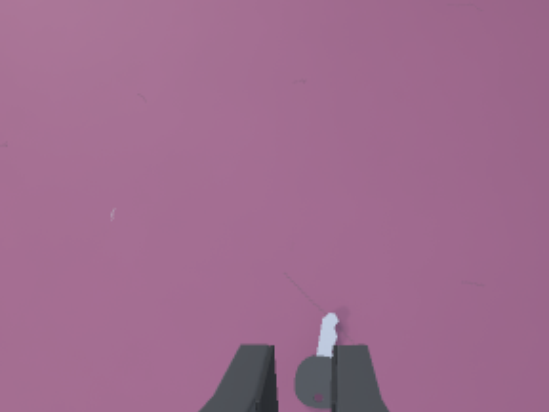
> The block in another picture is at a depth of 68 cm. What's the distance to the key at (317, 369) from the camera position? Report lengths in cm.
It's roughly 22.2 centimetres from the lens.
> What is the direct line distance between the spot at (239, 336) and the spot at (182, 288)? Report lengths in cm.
About 3.3 centimetres apart.
